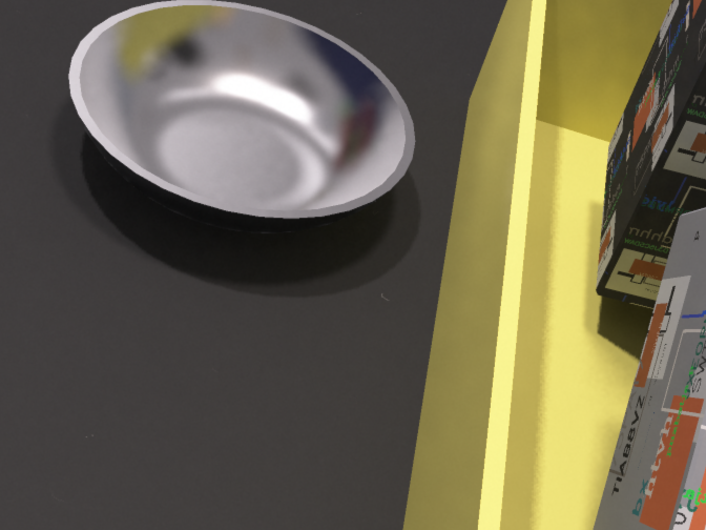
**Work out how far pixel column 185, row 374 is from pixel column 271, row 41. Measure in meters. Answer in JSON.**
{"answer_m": 0.135}

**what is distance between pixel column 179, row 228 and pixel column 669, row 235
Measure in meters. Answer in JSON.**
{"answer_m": 0.138}

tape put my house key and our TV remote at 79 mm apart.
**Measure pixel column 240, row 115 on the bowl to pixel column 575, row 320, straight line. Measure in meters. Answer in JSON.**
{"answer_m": 0.123}

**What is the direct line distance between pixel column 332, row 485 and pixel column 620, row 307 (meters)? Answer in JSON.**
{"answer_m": 0.122}

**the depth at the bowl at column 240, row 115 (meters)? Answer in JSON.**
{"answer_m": 0.459}

